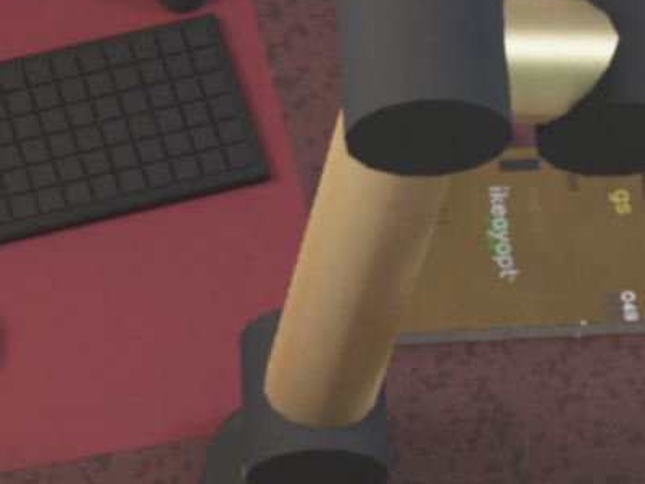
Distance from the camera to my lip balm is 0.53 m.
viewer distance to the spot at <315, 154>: 3.1 m
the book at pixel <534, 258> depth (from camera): 3.06 m
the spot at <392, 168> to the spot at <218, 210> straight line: 0.62 m
